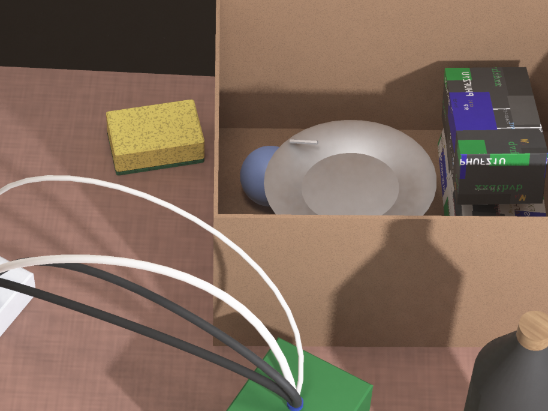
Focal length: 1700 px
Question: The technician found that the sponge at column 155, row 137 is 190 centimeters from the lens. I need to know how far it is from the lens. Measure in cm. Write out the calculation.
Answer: Depth = 190.0 cm, as given
No estimate is needed, so the answer is 190.0 cm.
